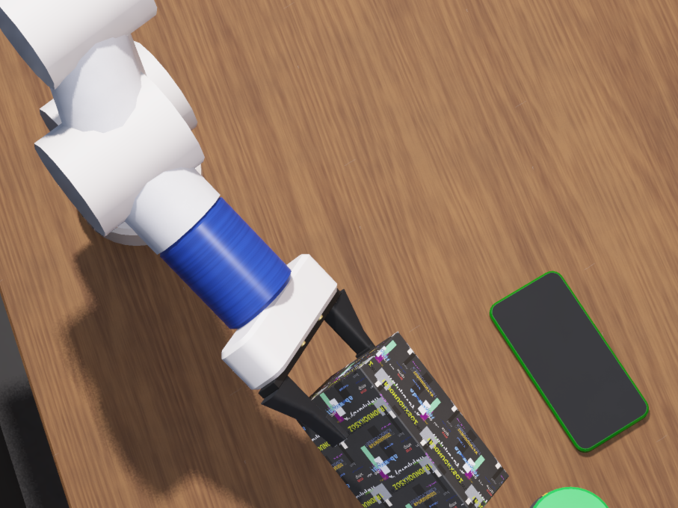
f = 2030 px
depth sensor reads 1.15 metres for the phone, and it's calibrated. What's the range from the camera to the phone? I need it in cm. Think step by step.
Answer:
Depth = 115.0 cm (your figure)
Answer: 115.0 cm
